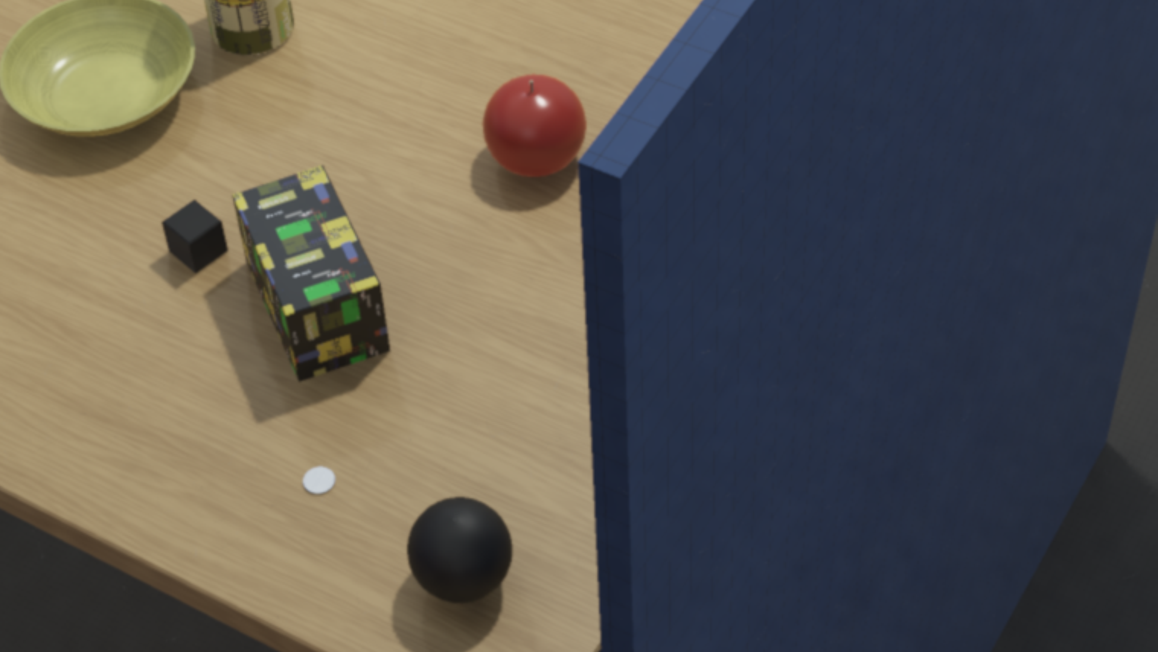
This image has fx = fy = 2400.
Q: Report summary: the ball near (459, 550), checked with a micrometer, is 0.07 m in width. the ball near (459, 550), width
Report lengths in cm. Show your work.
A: True span = 7.0 cm, as given
So the width is 7.0 cm.
